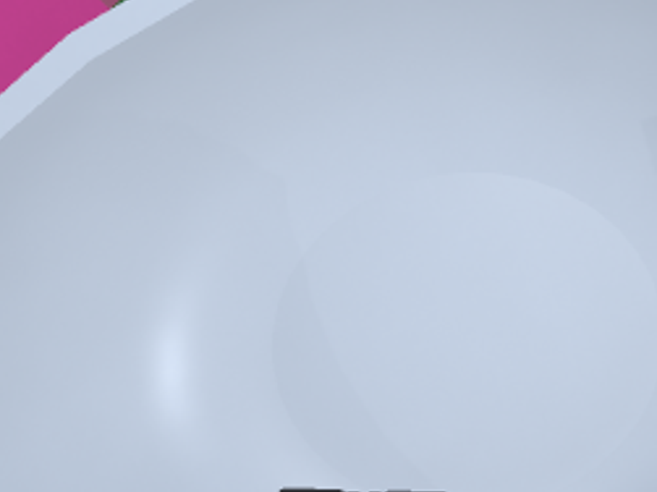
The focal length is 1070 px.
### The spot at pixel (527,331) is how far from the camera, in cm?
Along the camera's viewing axis, the spot at pixel (527,331) is 16.1 cm out.

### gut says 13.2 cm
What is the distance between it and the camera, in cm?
The camera sees the spot at pixel (527,331) at a depth of 16.1 cm.

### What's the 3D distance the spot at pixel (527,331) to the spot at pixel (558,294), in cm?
A straight line from the spot at pixel (527,331) to the spot at pixel (558,294) would be 0.8 cm long.

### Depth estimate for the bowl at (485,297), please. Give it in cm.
The camera sees the bowl at (485,297) at a depth of 15.9 cm.

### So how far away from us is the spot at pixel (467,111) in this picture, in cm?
The distance between the lens and the spot at pixel (467,111) is 14.5 cm.

